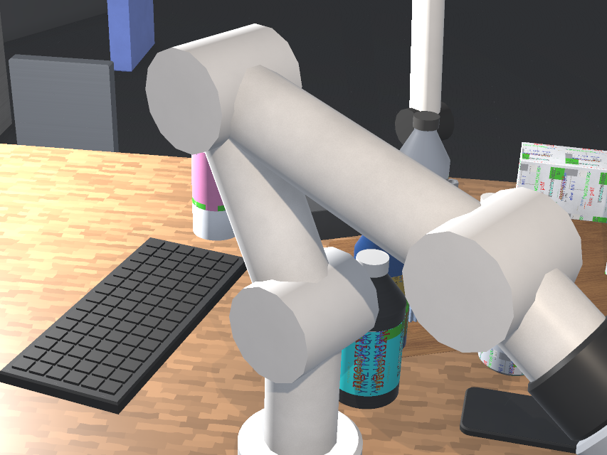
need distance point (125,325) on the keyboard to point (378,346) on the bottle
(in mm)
276
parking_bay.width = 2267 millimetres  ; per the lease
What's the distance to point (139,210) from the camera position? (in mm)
1333
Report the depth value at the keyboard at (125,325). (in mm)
1062
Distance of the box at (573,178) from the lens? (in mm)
1321
